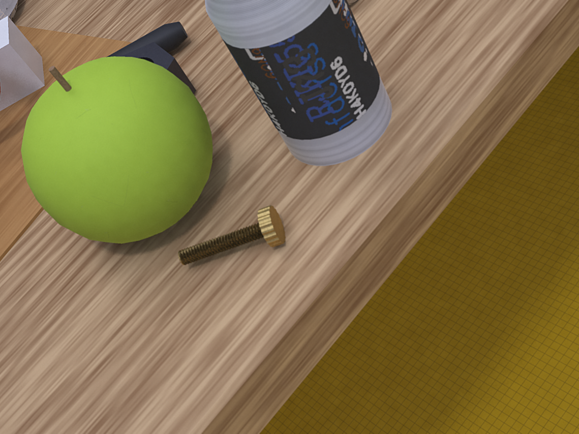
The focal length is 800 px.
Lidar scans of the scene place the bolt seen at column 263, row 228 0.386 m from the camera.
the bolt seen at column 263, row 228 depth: 0.386 m
